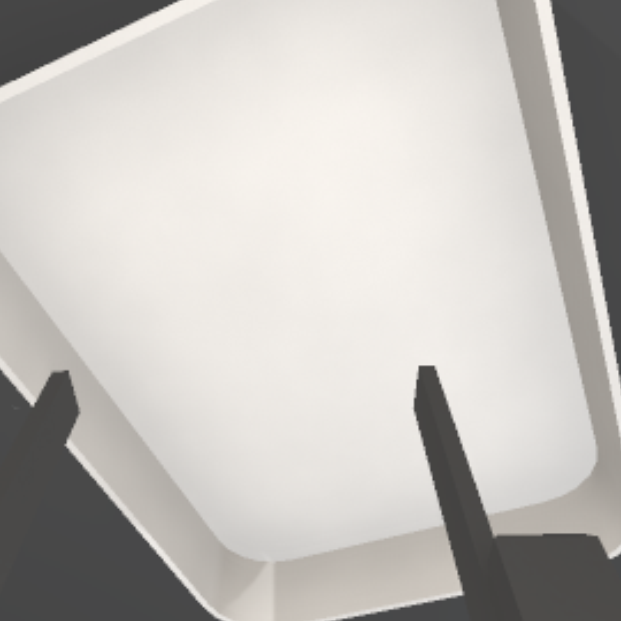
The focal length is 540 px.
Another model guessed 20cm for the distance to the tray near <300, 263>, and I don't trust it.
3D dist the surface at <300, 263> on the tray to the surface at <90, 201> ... 6.4cm.
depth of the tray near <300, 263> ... 16.6cm.
